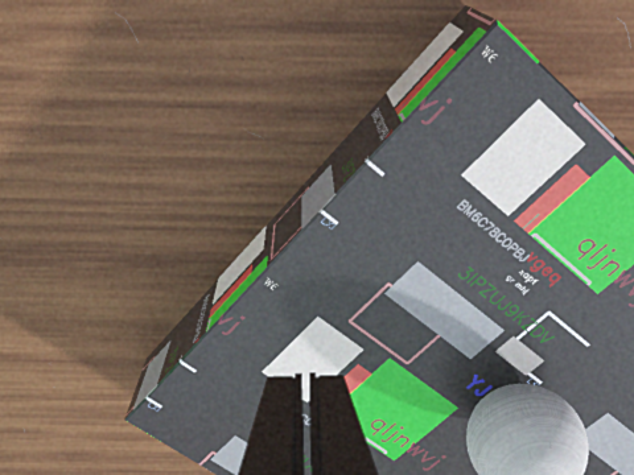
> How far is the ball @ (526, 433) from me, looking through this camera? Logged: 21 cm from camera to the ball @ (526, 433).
21 cm
